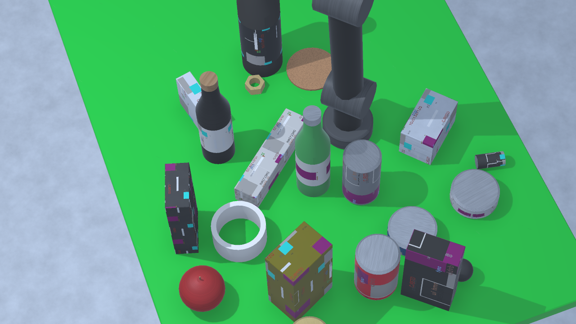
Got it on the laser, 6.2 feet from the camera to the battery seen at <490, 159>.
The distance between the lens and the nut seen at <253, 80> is 6.5 feet.
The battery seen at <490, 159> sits 6.2 feet from the camera.
